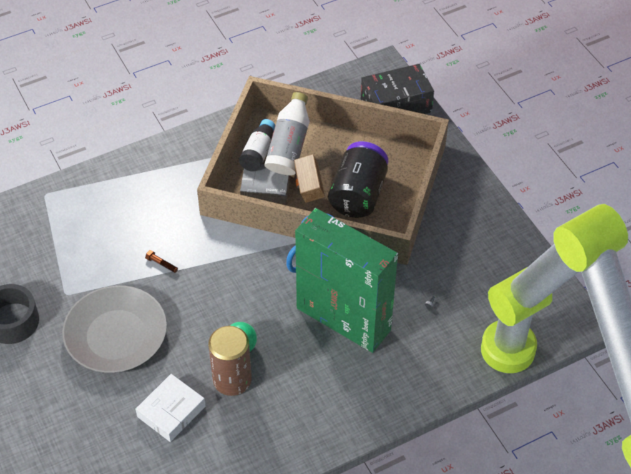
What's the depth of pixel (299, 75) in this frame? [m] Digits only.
3.55
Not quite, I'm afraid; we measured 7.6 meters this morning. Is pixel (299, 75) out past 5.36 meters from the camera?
yes
